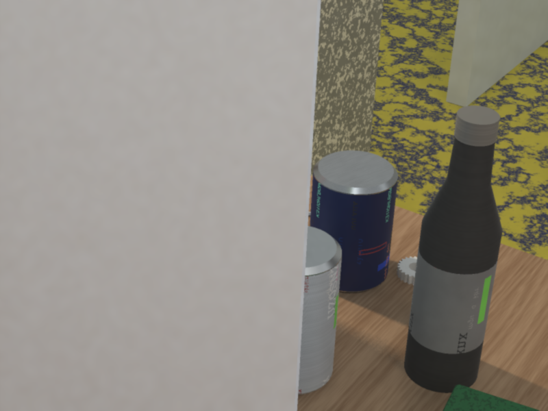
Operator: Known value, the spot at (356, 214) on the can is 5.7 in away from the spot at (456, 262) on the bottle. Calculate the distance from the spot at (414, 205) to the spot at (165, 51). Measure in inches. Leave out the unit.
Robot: 80.9
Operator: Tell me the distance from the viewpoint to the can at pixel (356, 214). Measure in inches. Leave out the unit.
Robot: 35.3
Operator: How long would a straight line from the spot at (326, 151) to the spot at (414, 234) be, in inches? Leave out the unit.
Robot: 52.4
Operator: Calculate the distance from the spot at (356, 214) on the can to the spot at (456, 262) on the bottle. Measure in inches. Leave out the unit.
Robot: 5.7
